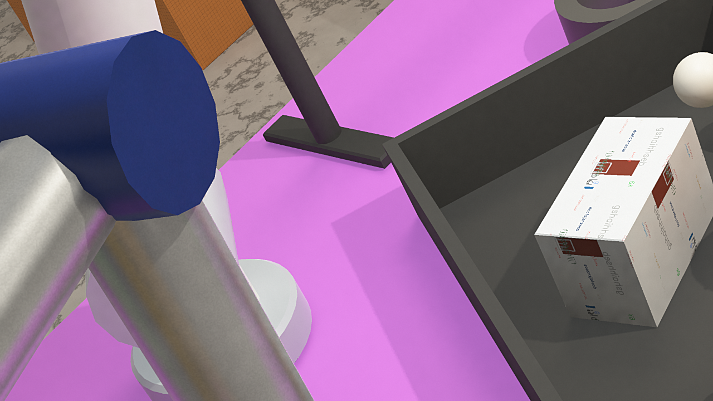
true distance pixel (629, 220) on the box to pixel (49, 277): 49 cm
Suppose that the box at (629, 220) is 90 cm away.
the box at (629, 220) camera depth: 90 cm
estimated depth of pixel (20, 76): 48 cm
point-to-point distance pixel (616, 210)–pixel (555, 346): 11 cm
